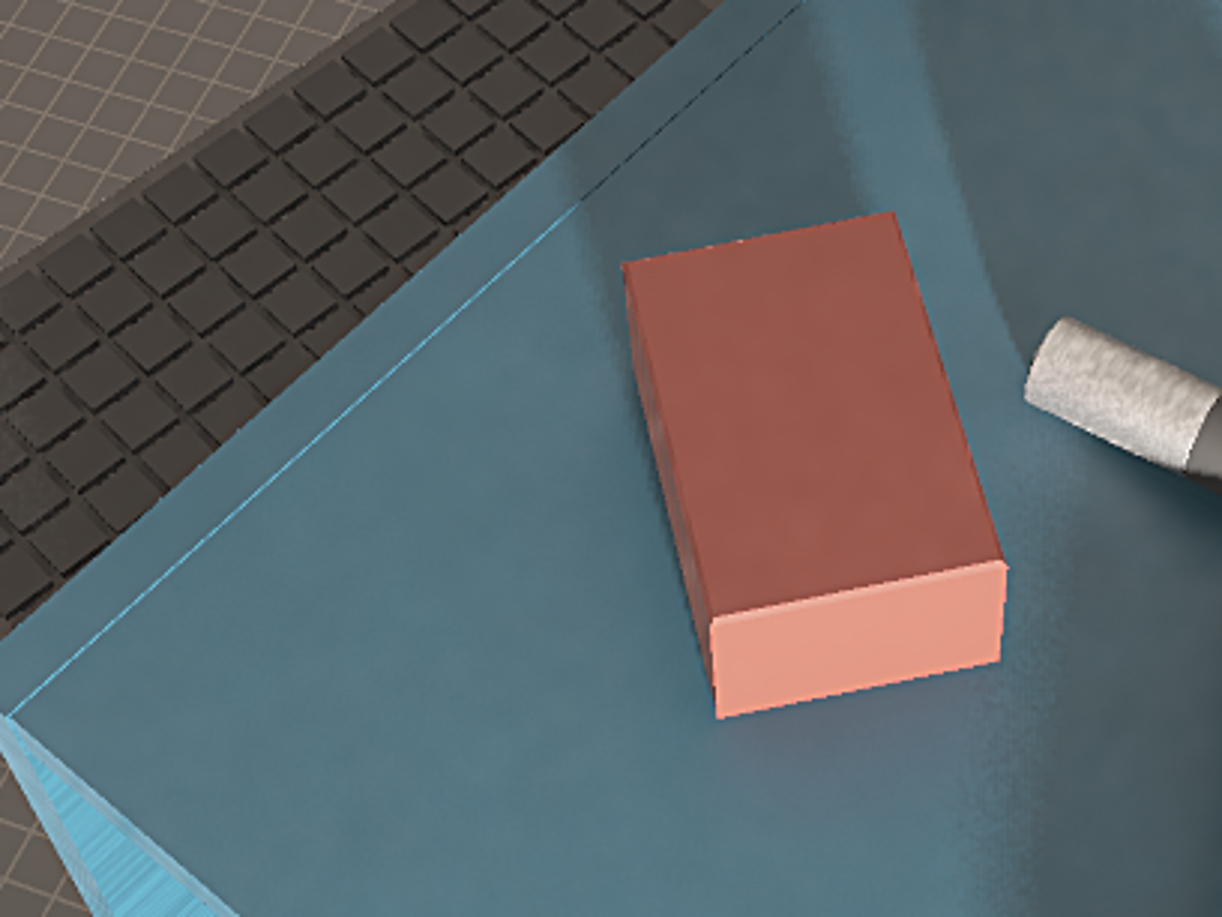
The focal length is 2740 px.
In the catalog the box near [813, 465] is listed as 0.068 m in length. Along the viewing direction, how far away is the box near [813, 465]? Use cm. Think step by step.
Physical span ≈ 6.8 cm (your figure)
Edges: (765, 238), (872, 684)
Apparent span = √((872 - 765)² + (684 - 238)²) = 459 px
Depth = focal length × physical span / apparent span = 2740 × 6.8 / 459 = 40.6 cm
